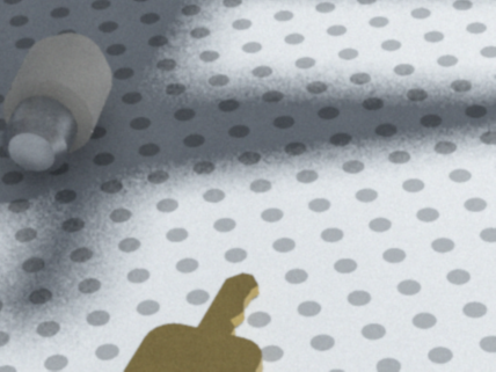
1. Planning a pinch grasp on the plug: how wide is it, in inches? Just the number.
0.9
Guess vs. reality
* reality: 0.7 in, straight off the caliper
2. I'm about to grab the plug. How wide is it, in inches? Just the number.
0.7
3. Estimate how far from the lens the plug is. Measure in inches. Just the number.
15.7
